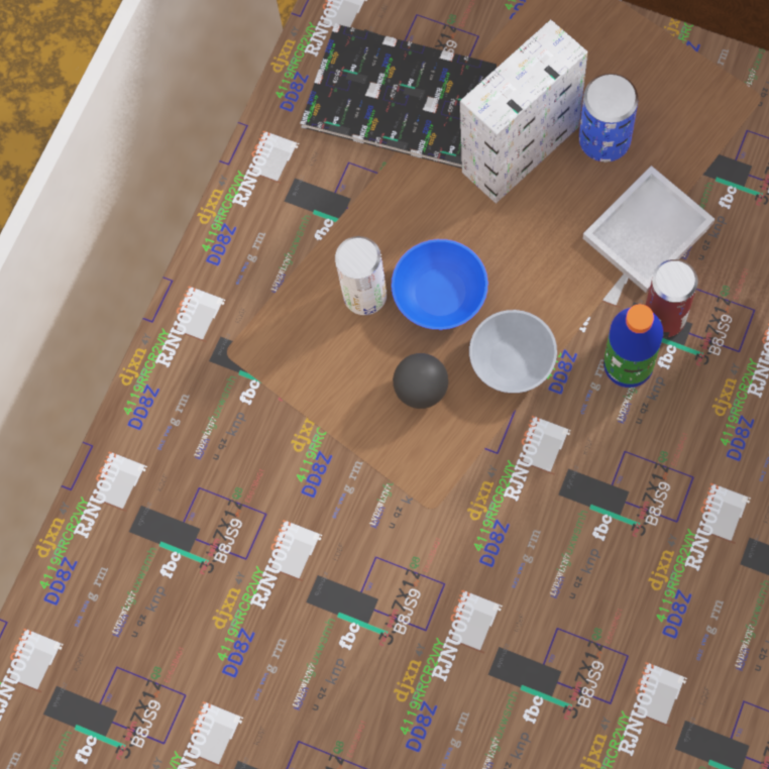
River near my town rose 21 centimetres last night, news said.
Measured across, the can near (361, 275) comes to 5 centimetres.
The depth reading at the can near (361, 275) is 204 centimetres.
